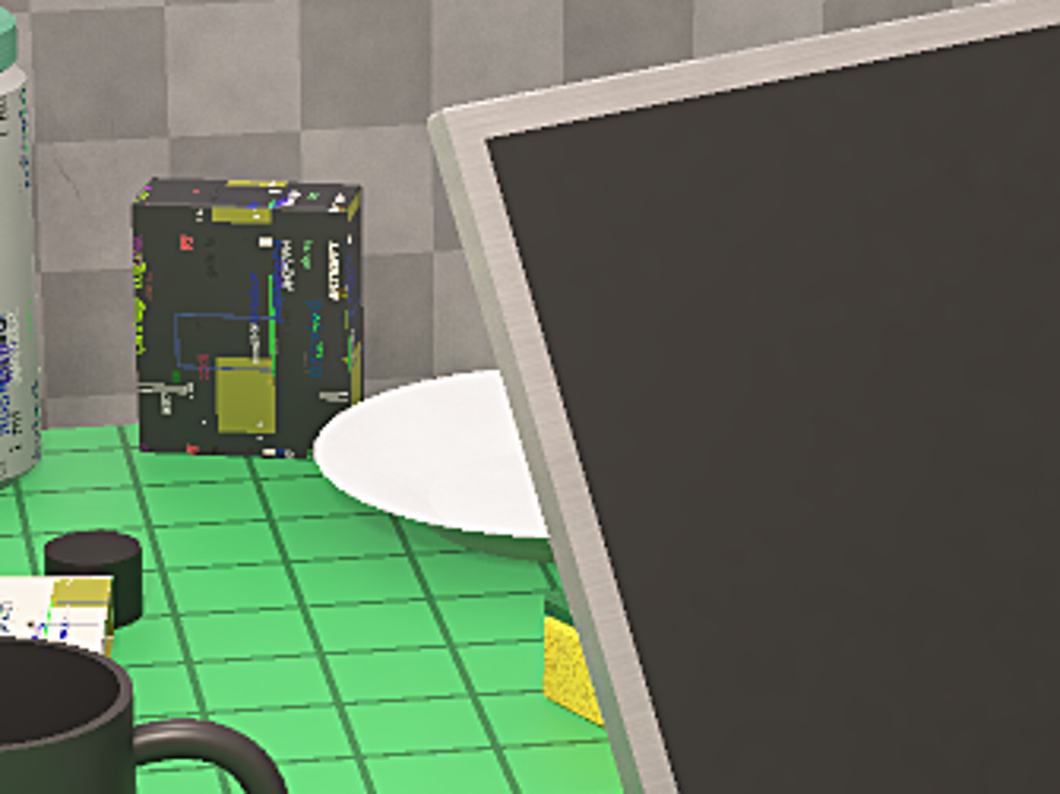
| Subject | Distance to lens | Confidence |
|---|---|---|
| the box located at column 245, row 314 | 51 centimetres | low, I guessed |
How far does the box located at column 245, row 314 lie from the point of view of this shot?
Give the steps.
Physical size ≈ 7.2 cm
Edges: (137, 319), (362, 319)
Size in the image = 362 - 137 = 225 px
Focal length ≈ 4320 px
Distance from the camera = focal length × physical size / size in the image = 4320 × 7.2 / 225 = 138.2 cm
